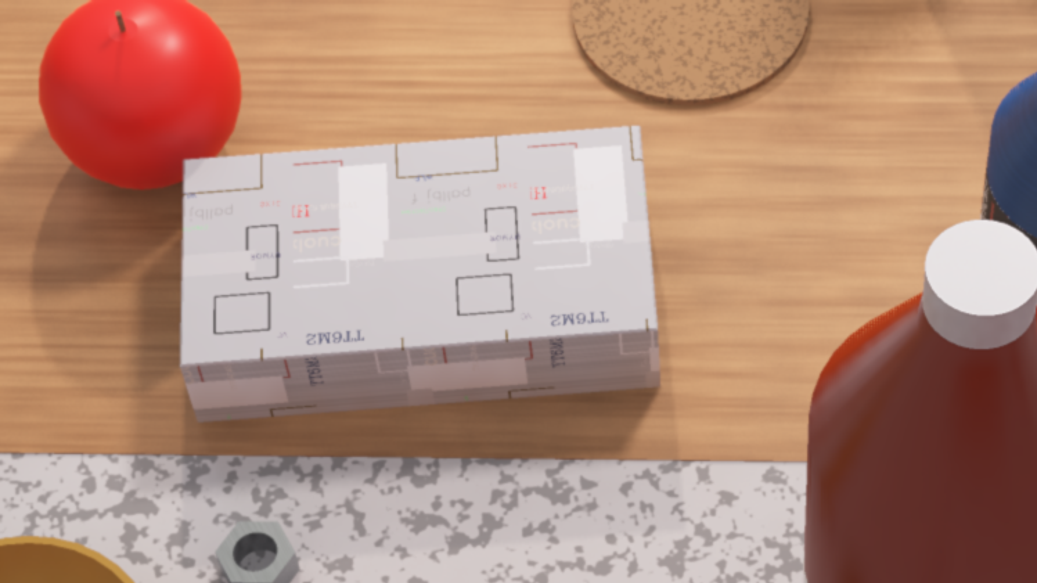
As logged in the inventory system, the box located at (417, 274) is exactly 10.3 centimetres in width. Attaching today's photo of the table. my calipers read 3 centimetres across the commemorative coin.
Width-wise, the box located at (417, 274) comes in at 10.3 centimetres.
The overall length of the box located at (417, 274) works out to 17.6 centimetres.
